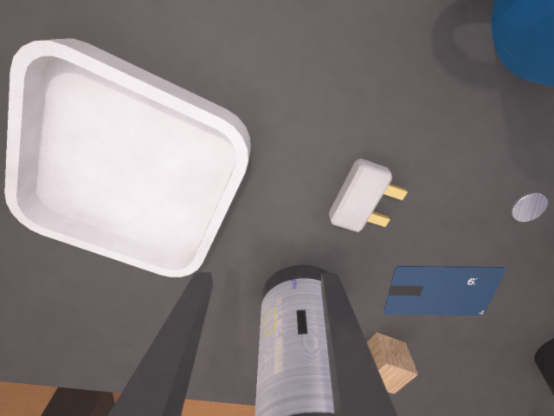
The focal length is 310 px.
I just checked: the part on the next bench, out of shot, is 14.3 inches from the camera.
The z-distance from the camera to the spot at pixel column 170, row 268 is 8.7 inches.
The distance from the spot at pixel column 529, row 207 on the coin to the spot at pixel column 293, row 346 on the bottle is 7.2 inches.
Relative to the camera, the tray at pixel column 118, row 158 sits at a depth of 7.7 inches.
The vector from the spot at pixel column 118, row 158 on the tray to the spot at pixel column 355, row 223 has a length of 6.1 inches.
